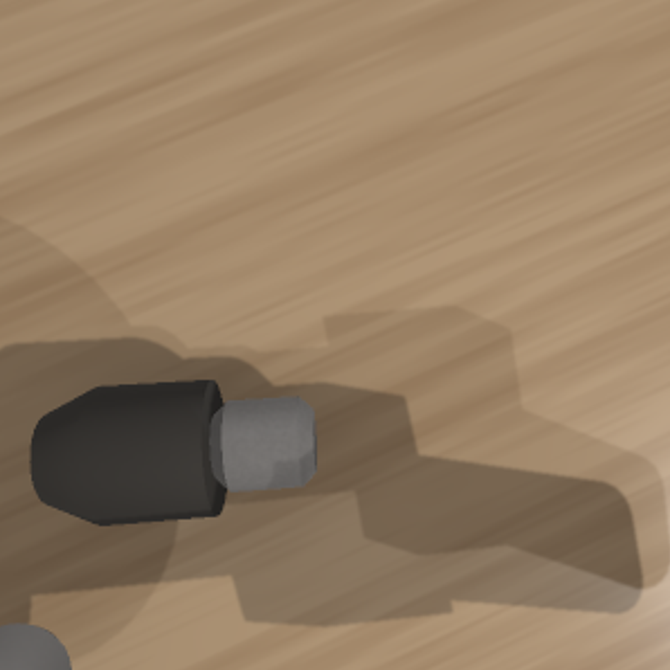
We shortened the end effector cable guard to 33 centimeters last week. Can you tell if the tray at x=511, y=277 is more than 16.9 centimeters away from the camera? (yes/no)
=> no
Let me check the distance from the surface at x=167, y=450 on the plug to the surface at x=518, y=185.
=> 6.6 centimeters
